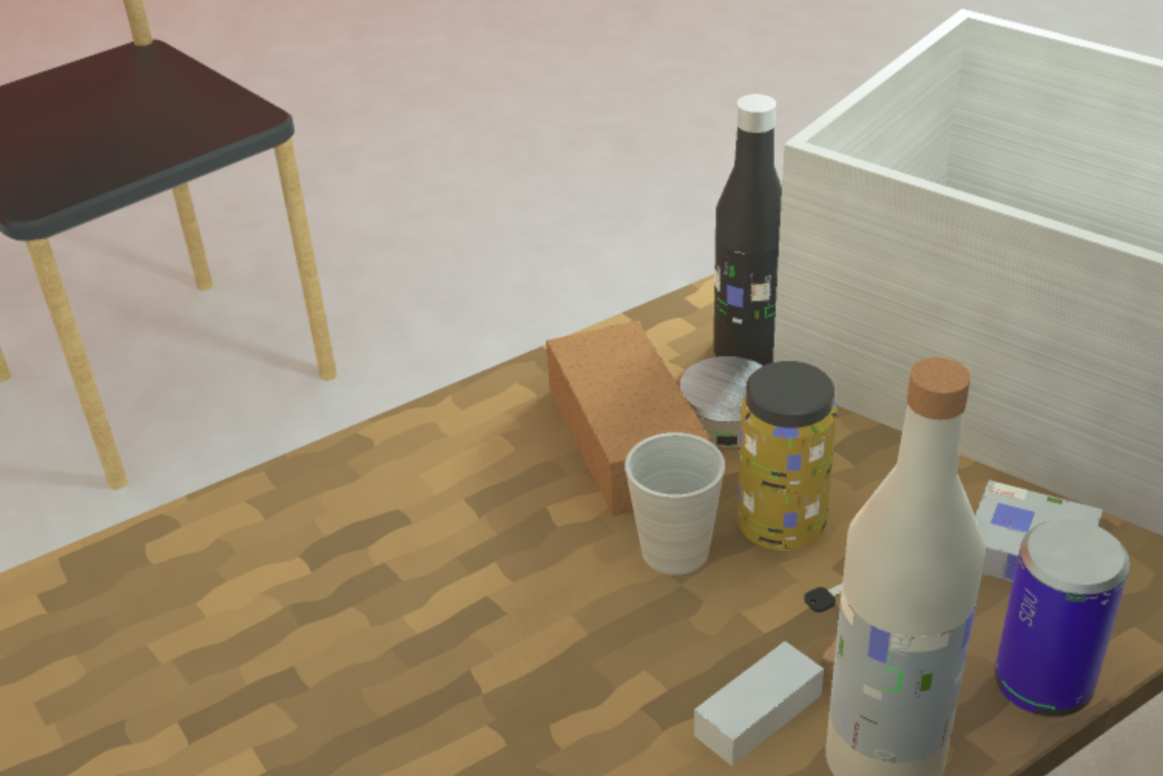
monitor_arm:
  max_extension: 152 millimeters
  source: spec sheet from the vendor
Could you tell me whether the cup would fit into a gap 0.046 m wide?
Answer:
No.
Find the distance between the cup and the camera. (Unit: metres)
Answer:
It's 0.994 m away.
